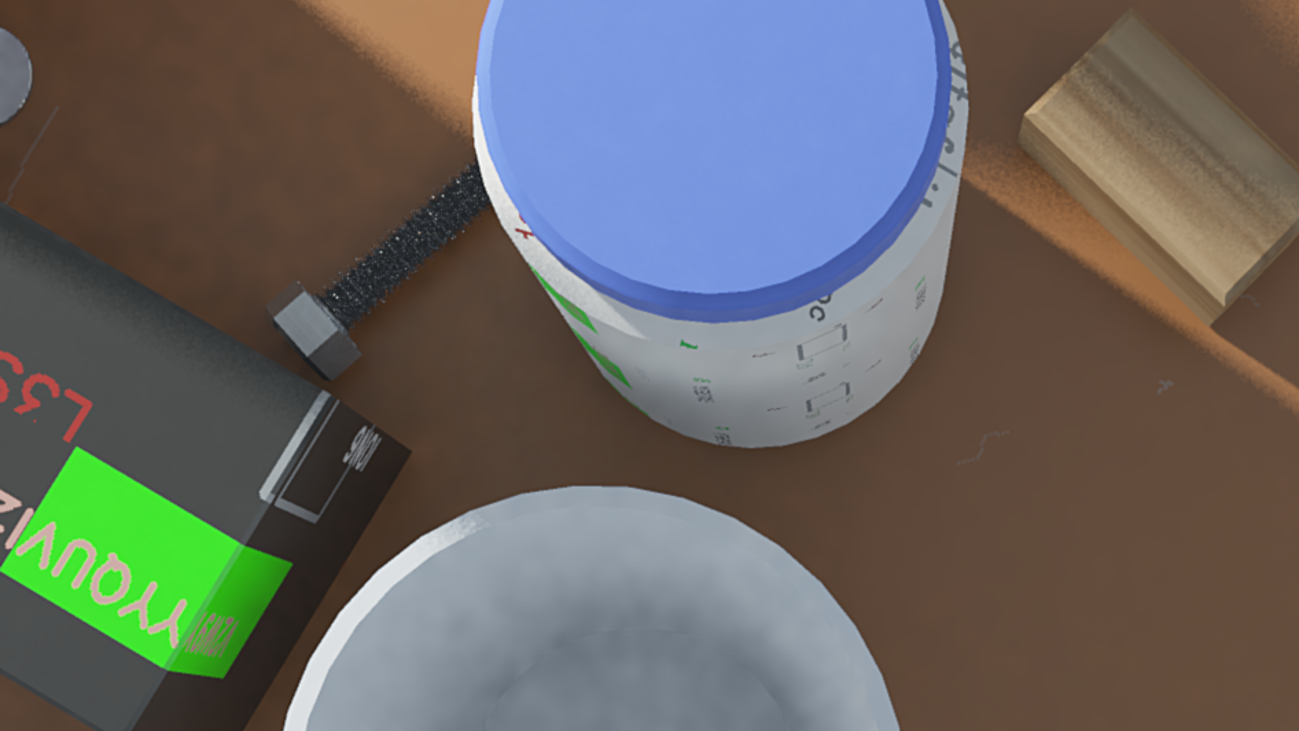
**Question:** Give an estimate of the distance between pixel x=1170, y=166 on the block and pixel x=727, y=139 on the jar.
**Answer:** 5.7 inches

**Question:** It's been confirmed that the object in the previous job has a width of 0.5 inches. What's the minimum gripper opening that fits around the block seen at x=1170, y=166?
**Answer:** 1.2 inches

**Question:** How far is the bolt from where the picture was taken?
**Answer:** 21.2 inches

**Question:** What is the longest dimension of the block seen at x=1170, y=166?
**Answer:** 1.9 inches

